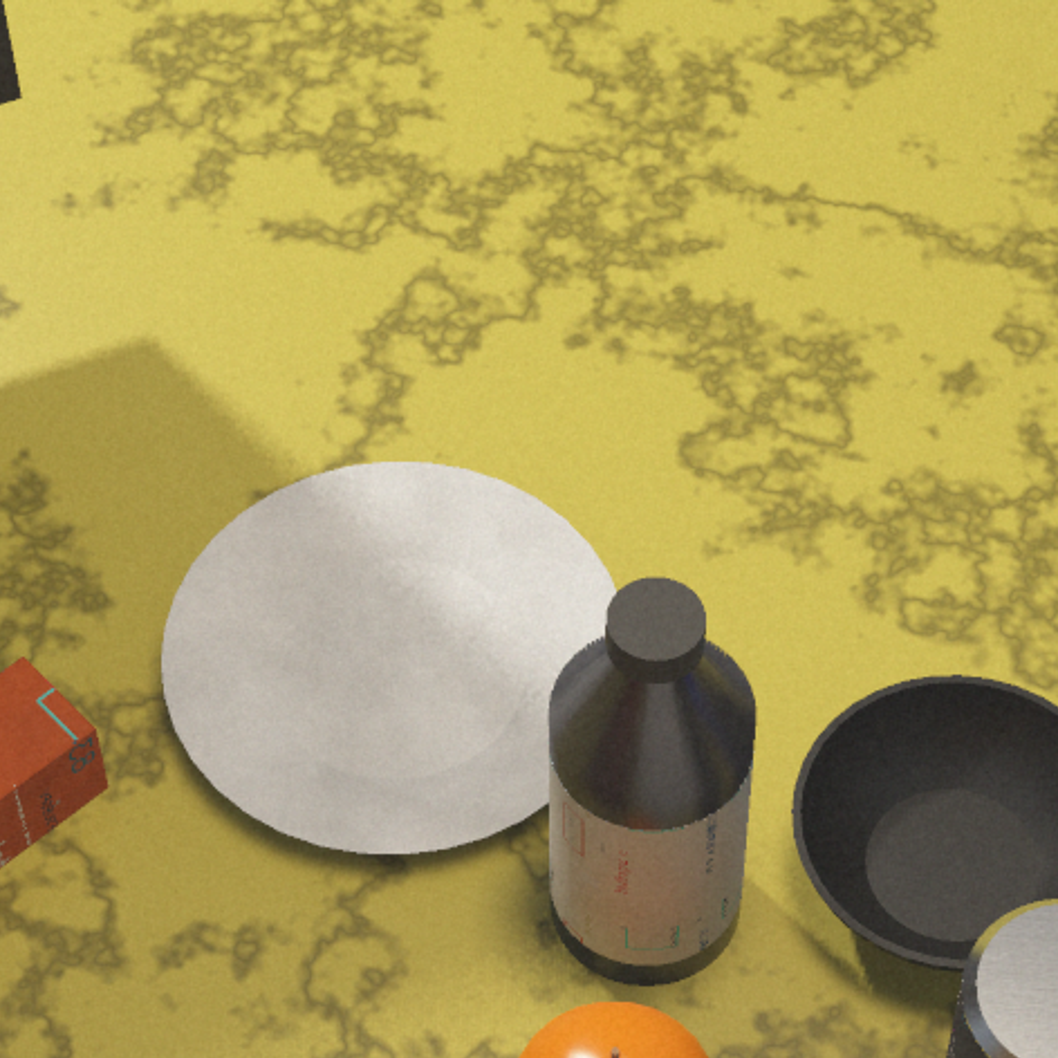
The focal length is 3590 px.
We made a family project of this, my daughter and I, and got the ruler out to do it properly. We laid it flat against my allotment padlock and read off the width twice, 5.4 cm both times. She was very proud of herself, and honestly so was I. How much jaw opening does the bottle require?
about 6.2 cm
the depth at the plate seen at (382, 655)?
about 126.7 cm
